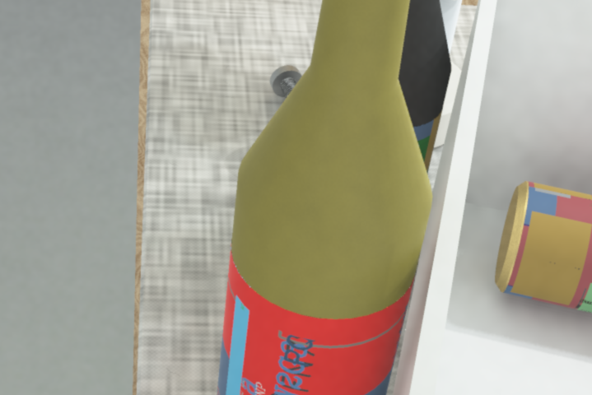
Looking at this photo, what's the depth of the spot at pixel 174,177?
72.3 centimetres

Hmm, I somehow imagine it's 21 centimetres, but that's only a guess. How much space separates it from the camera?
72.3 centimetres

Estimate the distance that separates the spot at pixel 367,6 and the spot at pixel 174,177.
36.9 centimetres

